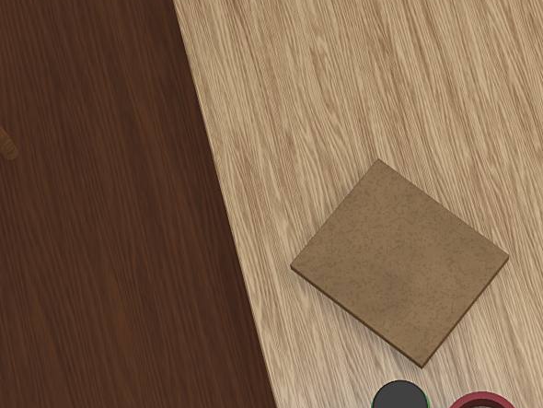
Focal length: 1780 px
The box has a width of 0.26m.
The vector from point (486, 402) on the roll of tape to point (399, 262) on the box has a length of 0.25m.
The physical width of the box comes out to 0.26m.
